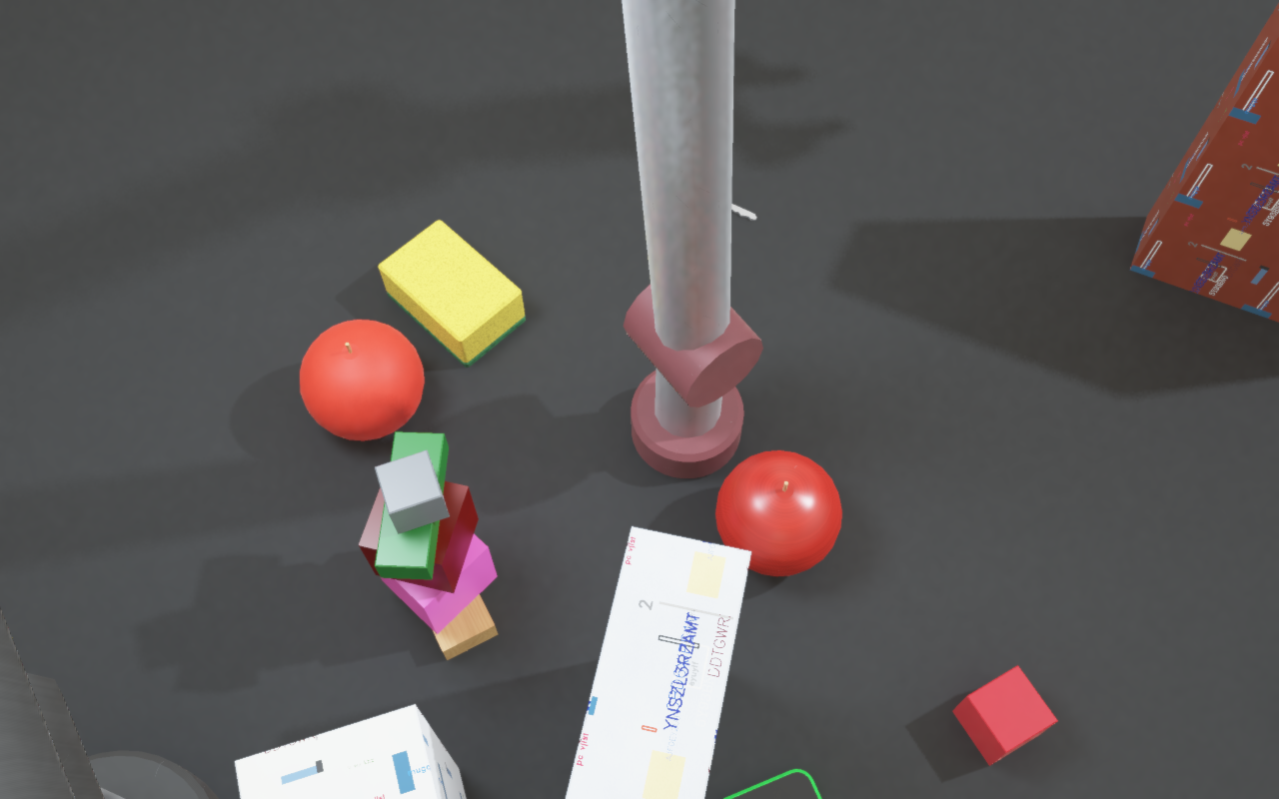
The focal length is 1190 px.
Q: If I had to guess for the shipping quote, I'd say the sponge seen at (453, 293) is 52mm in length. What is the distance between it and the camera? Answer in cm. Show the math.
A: Physical size ≈ 9.9 cm
Opposite edges: (404, 246), (503, 338)
Size in pixels = sqrt((503 - 404)^2 + (338 - 246)^2) = 135 px
Distance = focal length * physical size / size in pixels = 1190 * 9.9 / 135 = 87.3 cm
